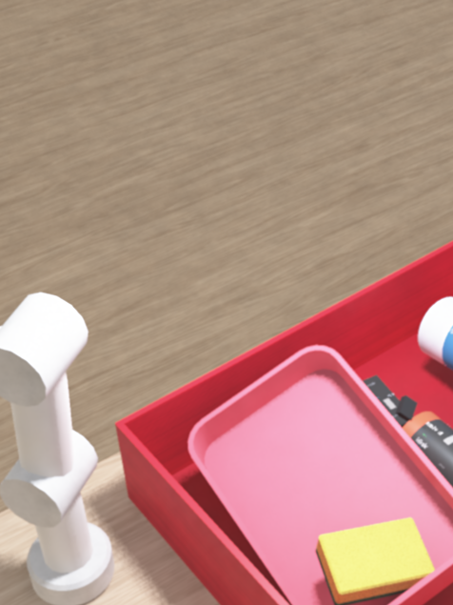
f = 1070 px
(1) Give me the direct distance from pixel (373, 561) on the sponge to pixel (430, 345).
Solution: 32.4 centimeters.
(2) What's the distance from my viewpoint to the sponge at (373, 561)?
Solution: 101.4 centimeters.
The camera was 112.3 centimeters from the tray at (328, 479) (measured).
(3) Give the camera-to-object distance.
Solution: 112.3 centimeters.
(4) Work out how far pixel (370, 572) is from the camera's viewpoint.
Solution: 100.6 centimeters.
